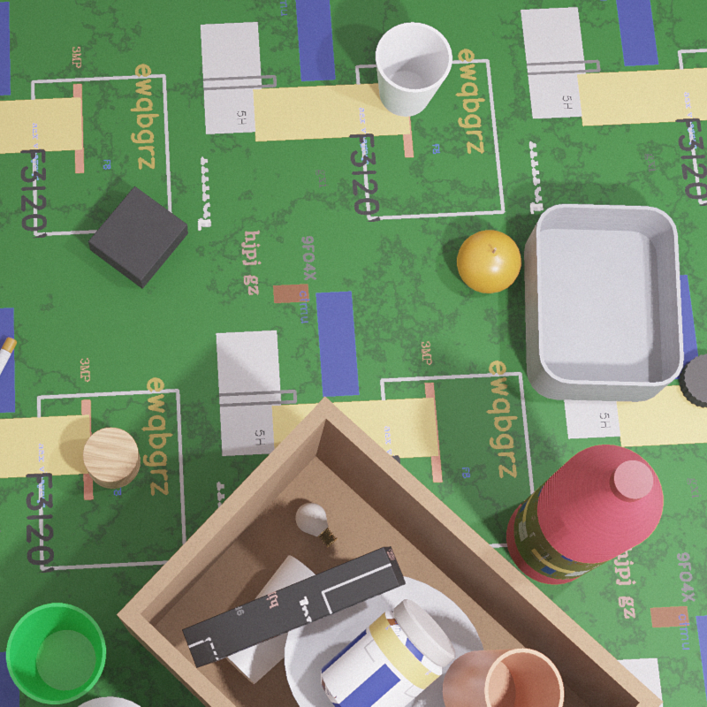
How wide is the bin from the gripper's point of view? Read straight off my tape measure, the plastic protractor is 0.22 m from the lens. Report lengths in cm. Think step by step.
Depth: about 149.9 cm
Edges: (525, 304), (679, 301)
Apparent size = sqrt((679 - 525)^2 + (304 - 301)^2) = 154 px
Focal length: about 1540 px
True size = depth * apparent size / focal length = 149.9 * 154 / 1540 = 15.0 cm
